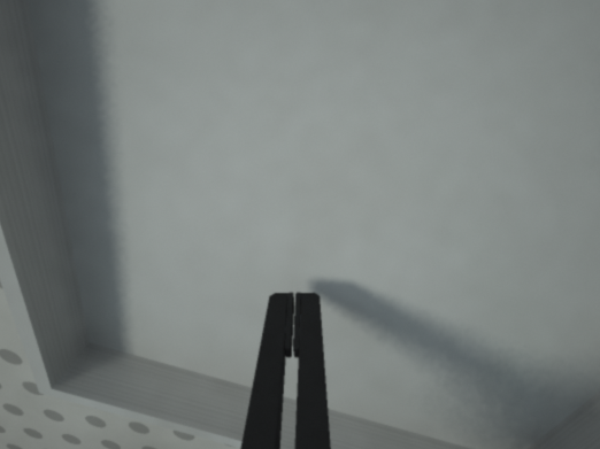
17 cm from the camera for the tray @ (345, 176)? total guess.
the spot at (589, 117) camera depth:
9 cm
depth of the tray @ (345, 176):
12 cm
